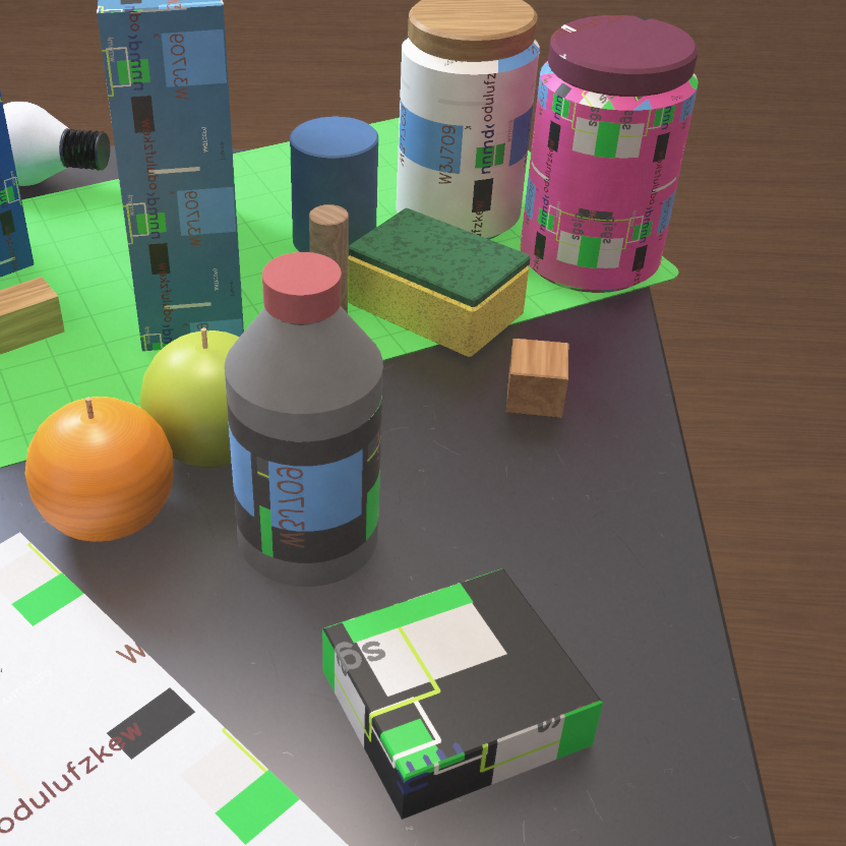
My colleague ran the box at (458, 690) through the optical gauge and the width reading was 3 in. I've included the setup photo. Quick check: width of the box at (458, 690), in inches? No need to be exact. 3 in wide.
